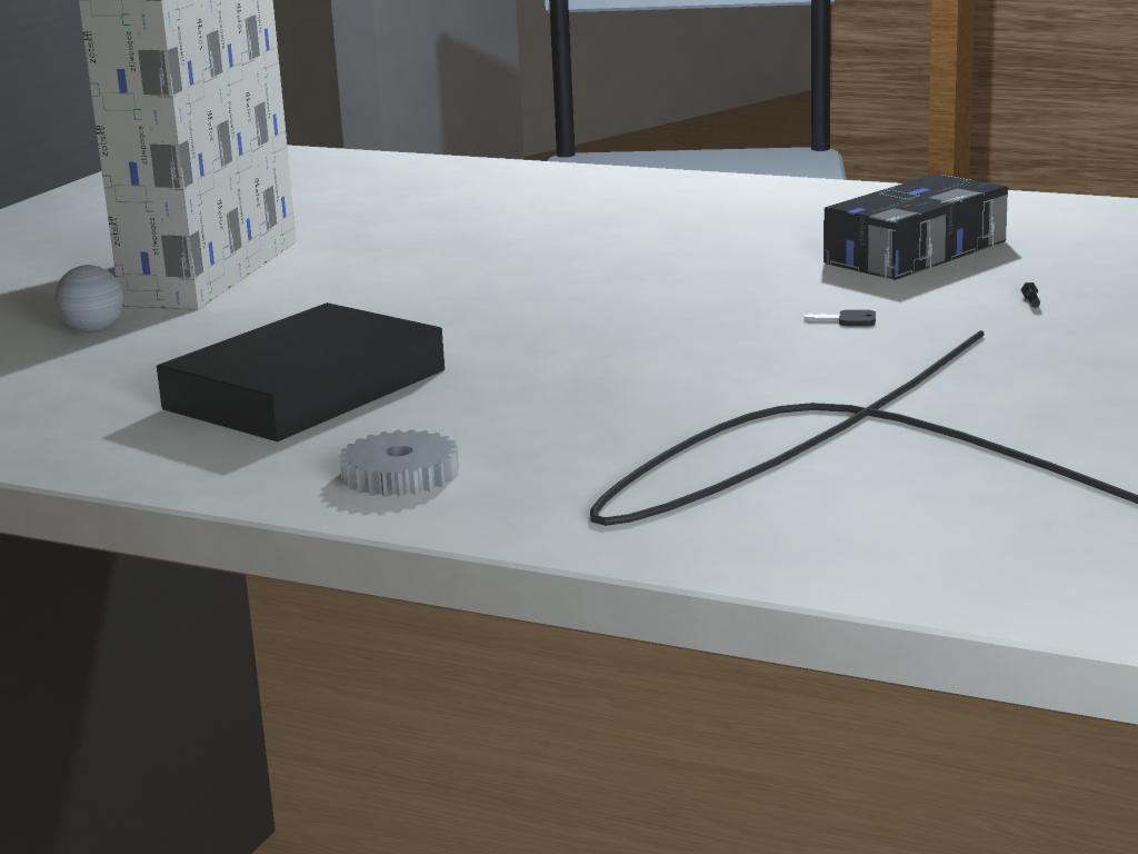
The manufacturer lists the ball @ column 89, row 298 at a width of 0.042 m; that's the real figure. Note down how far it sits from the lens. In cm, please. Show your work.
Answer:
Real size ≈ 4.2 cm (your figure)
Opposite edges: (55, 298), (122, 298)
Size in pixels = 122 − 55 = 67 px
Focal length ≈ 1930 px
Distance from the camera = focal length × real size ÷ size in pixels = 1930 × 4.2 ÷ 67 = 121.0 cm
